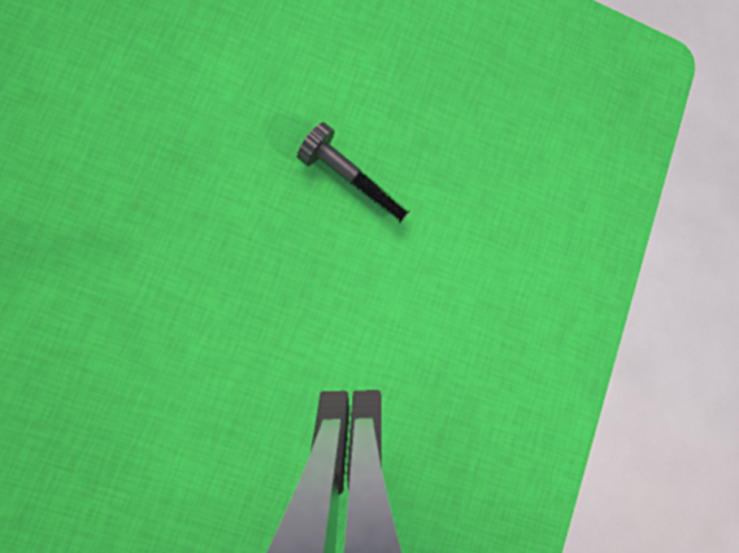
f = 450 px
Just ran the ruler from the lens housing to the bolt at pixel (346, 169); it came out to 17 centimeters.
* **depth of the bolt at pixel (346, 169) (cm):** 17
